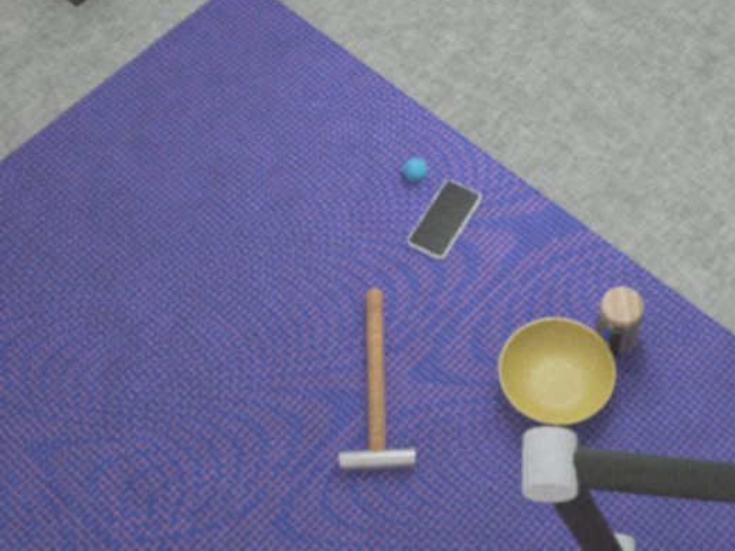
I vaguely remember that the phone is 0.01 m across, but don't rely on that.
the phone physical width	0.07 m
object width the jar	0.07 m
